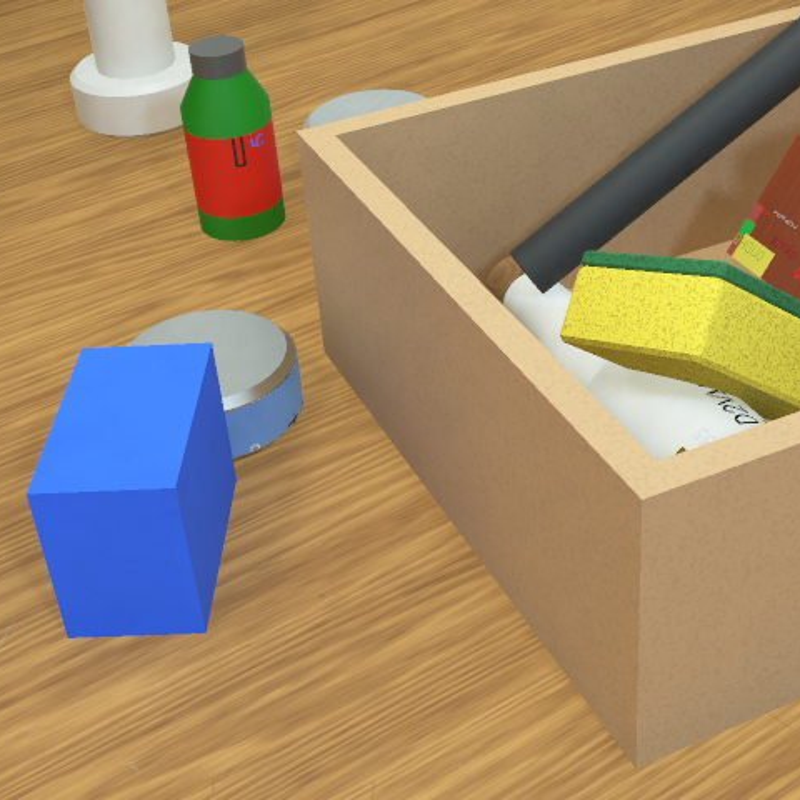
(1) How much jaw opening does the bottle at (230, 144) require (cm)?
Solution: roughly 4.7 cm
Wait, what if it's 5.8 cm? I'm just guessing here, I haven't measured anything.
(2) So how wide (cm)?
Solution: roughly 4.7 cm
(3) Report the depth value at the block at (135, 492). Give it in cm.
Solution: roughly 53.6 cm
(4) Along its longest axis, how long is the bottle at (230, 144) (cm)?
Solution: roughly 11.1 cm
